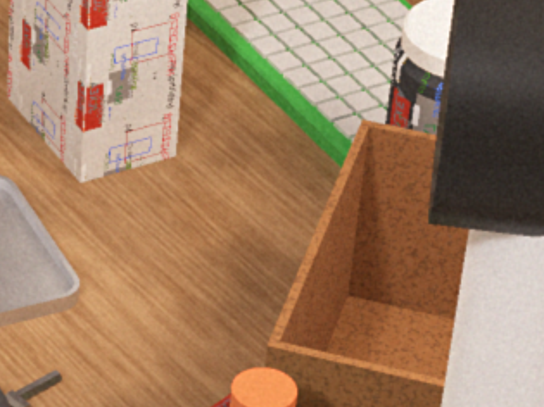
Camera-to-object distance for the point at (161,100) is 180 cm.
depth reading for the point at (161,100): 180 cm
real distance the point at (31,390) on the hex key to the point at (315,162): 30.9 cm
